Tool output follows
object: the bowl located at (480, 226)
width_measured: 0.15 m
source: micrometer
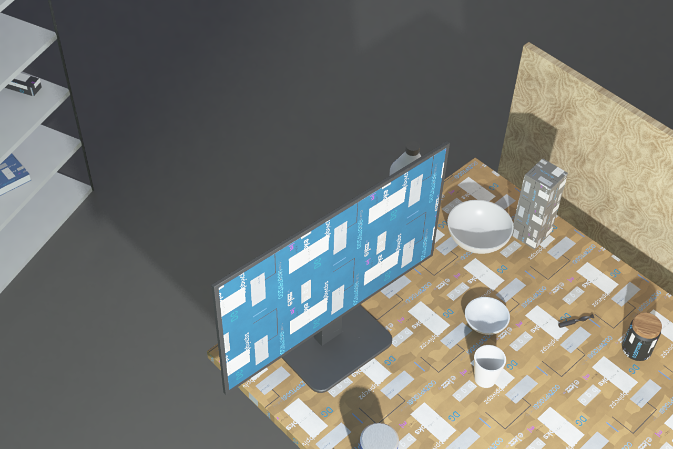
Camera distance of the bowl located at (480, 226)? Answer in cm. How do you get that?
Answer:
Actual size ≈ 15.0 cm, as given
Edges: (448, 218), (511, 234)
Size in pixels = sqrt((511 - 448)^2 + (234 - 218)^2) = 65 px
Focal length ≈ 1020 px
Depth = focal length * actual size / size in pixels = 1020 * 15.0 / 65 = 235.4 cm
